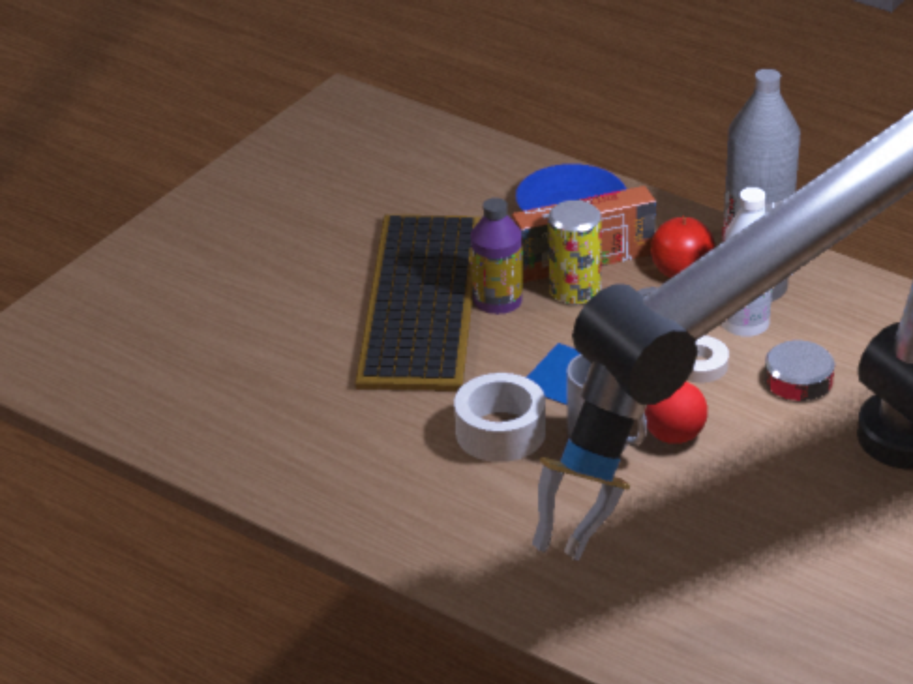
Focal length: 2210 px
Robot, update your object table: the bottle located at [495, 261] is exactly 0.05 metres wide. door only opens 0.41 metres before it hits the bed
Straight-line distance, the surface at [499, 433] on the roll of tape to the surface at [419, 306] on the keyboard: 0.25 metres.
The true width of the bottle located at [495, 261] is 0.05 metres.
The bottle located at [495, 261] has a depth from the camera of 2.25 metres.
